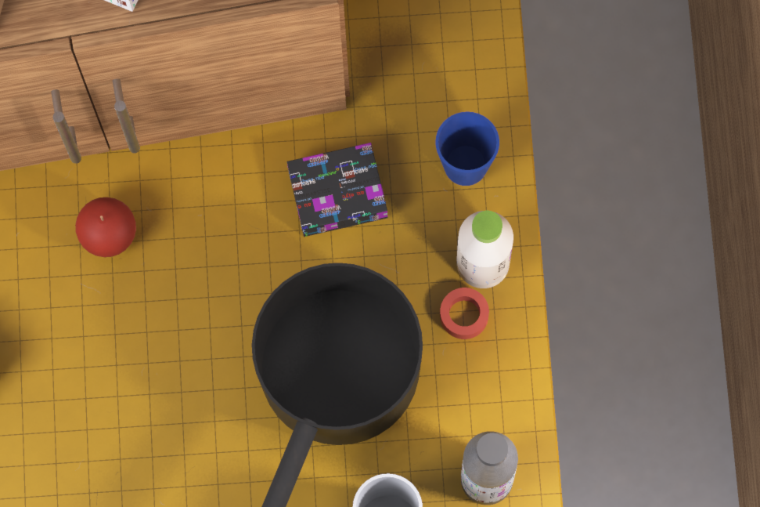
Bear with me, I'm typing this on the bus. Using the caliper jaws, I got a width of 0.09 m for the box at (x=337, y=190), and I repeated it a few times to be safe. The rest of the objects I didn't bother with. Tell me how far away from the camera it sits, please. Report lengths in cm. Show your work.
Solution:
Real span ≈ 9.0 cm (from the question)
Edges: (295, 199), (379, 180)
Span in pixels = √((379 − 295)² + (199 − 180)²) = 86 px
Focal length ≈ 2560 px
Distance = focal length × real span / span in pixels = 2560 × 9.0 / 86 = 267.9 cm
